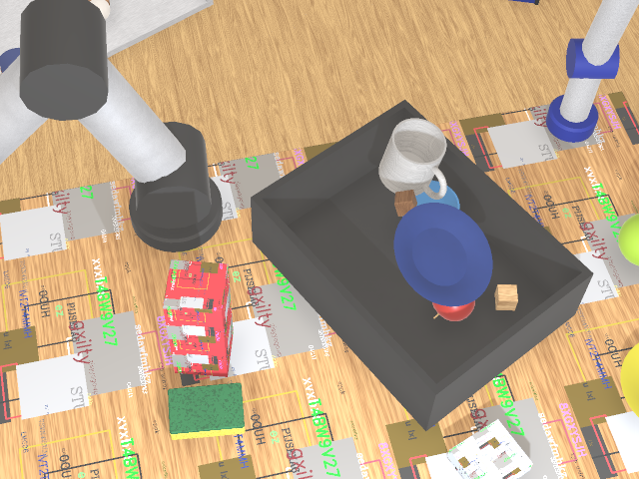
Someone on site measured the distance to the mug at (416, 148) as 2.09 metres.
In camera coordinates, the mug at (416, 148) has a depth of 2.09 metres.
